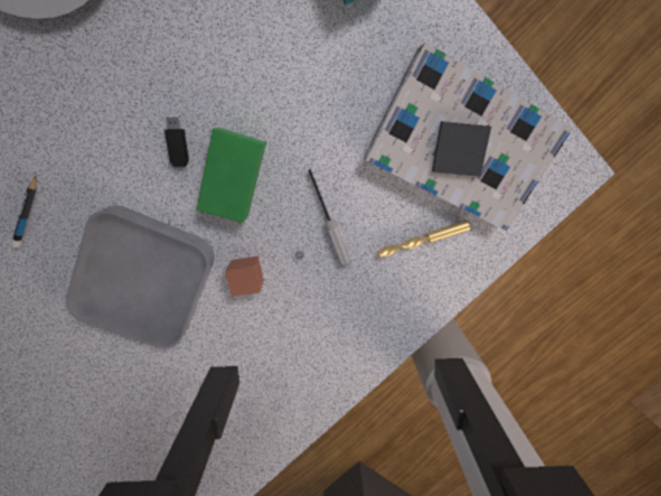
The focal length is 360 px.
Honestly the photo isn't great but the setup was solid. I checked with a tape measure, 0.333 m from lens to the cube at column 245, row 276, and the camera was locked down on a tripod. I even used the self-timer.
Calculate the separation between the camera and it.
0.333 m
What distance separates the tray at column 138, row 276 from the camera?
0.356 m
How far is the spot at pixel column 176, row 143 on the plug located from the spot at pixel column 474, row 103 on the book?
0.253 m
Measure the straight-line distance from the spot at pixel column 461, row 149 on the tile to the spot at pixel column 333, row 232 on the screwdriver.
0.132 m
